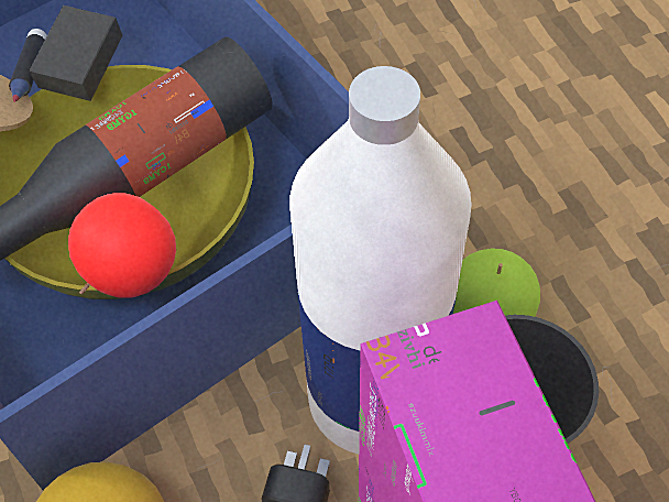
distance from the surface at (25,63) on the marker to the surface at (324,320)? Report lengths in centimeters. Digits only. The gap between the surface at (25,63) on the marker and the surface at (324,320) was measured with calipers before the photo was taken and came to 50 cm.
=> 50
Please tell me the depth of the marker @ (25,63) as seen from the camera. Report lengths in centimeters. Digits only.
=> 102.9
